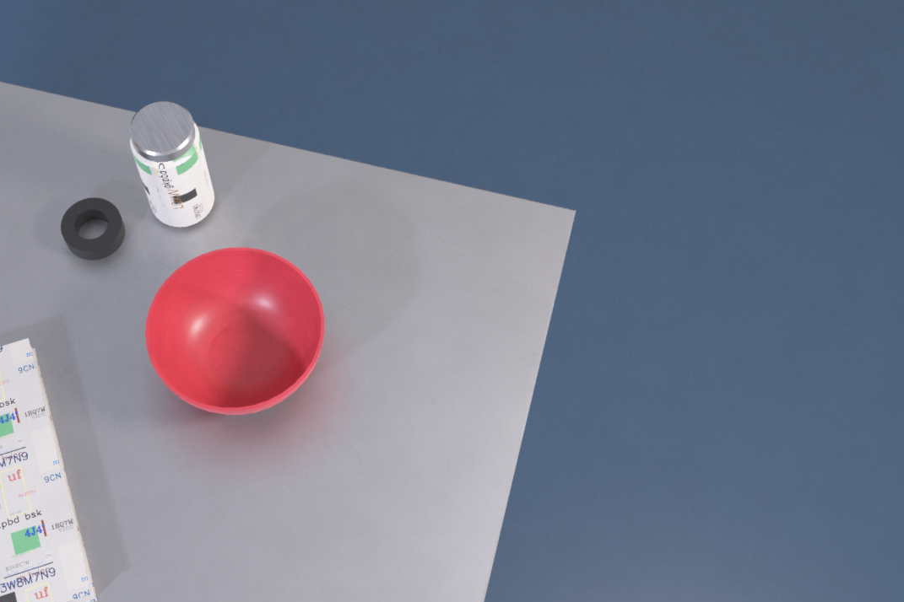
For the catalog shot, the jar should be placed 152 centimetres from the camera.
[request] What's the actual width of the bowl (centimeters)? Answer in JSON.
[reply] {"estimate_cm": 15.5}
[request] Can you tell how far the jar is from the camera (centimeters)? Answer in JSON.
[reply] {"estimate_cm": 117.2}
